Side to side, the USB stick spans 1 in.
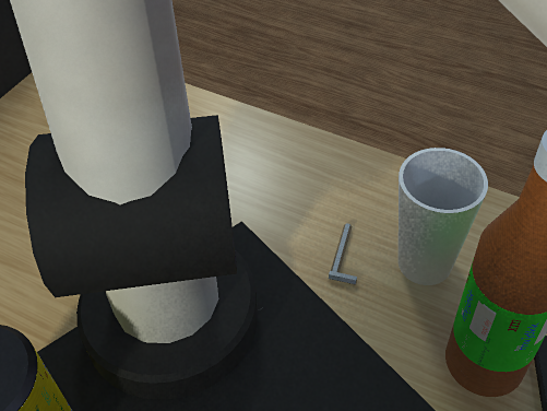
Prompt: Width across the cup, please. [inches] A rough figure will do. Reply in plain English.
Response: Close to 2 in.

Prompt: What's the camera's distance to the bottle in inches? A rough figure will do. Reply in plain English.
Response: It's roughly 16 in from the lens.

